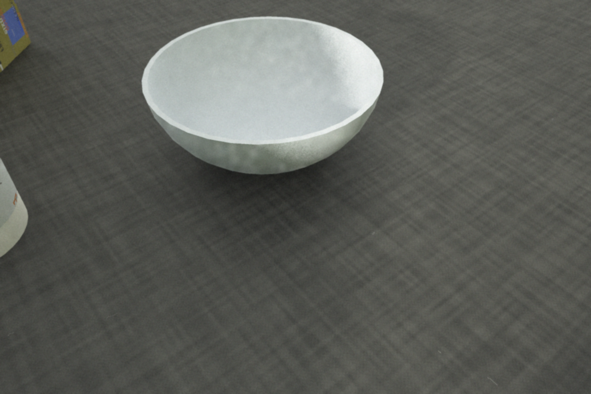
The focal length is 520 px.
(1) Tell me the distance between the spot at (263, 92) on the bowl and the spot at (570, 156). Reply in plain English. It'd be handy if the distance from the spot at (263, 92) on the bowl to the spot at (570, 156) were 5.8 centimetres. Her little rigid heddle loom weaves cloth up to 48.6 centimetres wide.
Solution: A string stretched from the spot at (263, 92) on the bowl to the spot at (570, 156) would measure 19.8 centimetres.
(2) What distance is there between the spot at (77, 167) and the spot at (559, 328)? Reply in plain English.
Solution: Measured point to point, the spot at (77, 167) and the spot at (559, 328) are 26.9 centimetres apart.
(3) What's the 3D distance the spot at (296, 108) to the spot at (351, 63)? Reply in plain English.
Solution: From the spot at (296, 108) to the spot at (351, 63) it is 4.6 centimetres.
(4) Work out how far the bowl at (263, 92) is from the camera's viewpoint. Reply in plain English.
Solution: The distance between the lens and the bowl at (263, 92) is 35.3 centimetres.
